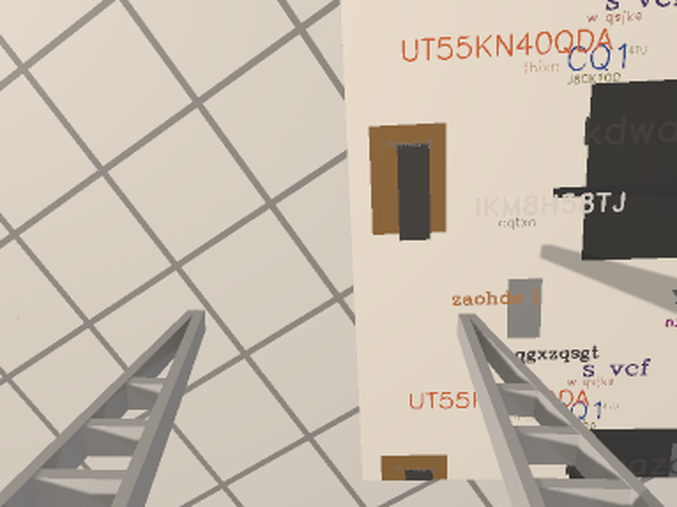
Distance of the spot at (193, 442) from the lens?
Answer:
11.5 inches
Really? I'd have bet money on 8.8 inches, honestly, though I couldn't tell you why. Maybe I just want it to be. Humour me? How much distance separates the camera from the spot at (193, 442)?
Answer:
11.5 inches
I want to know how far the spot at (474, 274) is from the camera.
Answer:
10.4 inches
